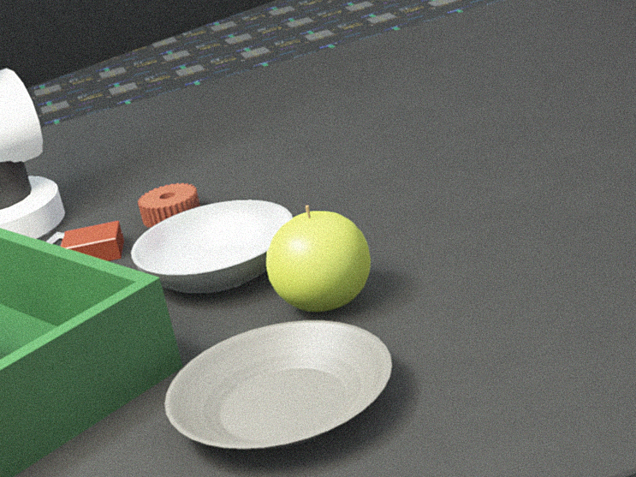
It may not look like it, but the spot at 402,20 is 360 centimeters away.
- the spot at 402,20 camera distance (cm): 360
